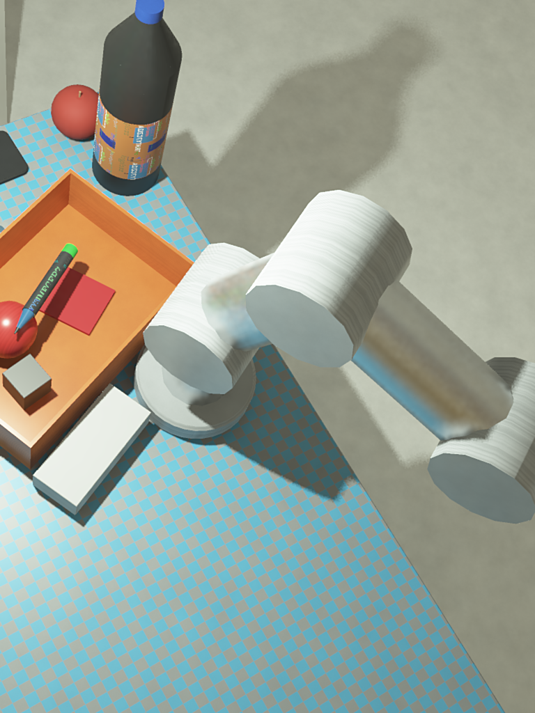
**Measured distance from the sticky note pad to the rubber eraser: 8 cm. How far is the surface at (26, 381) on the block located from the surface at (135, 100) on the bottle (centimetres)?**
Around 34.1 centimetres.

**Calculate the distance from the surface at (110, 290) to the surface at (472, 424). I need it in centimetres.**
Around 53.2 centimetres.

